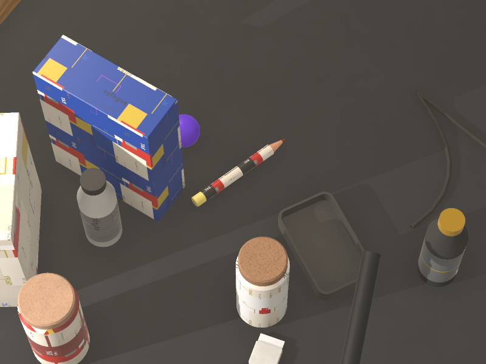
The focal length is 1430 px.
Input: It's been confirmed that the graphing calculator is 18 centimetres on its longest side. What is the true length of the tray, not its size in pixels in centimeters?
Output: Around 13 centimetres
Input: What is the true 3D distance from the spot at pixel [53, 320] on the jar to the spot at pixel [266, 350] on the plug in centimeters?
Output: Around 28 centimetres
